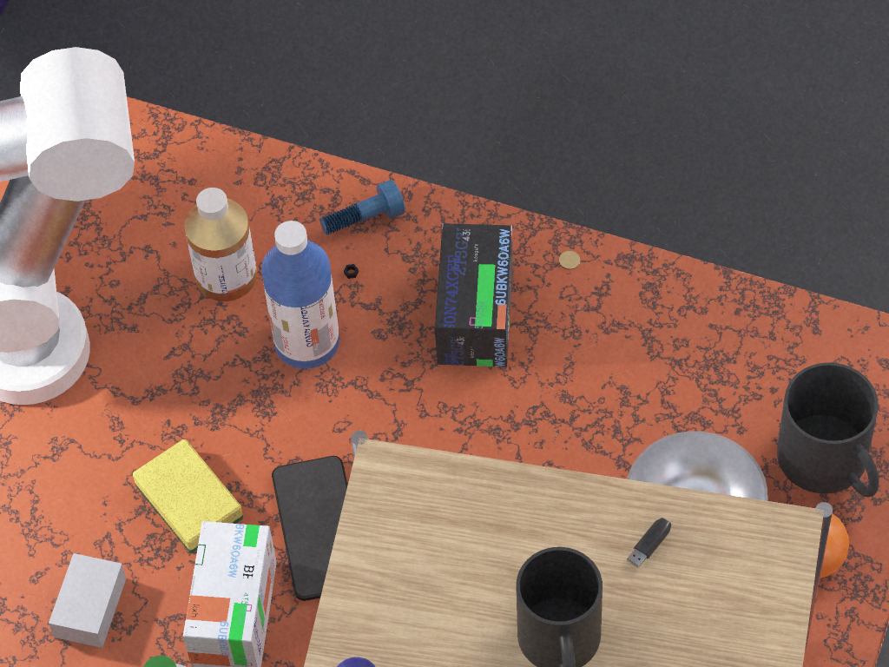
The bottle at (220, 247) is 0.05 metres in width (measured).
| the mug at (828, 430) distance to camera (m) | 2.09 |
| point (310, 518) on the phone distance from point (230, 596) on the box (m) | 0.12 |
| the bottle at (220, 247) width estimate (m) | 0.05 |
